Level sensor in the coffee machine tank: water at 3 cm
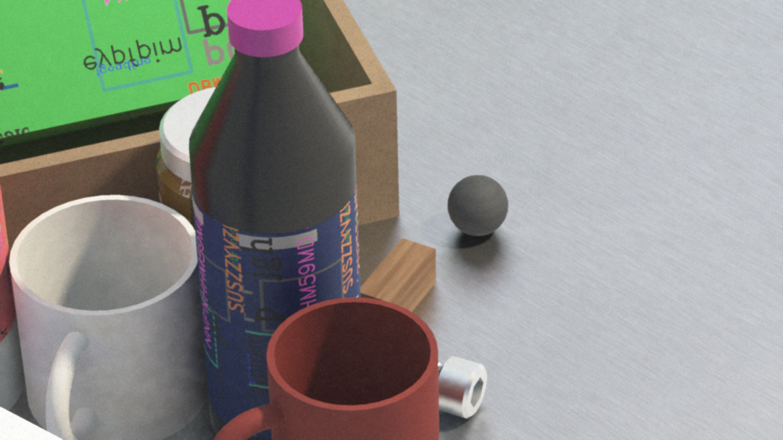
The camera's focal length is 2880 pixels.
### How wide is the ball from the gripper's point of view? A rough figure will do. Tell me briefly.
Somewhere near 3 cm.

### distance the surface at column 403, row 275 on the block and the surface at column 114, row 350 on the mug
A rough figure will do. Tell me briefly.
Somewhere around 16 cm.

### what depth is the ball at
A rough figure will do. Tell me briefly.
About 136 cm from the camera.

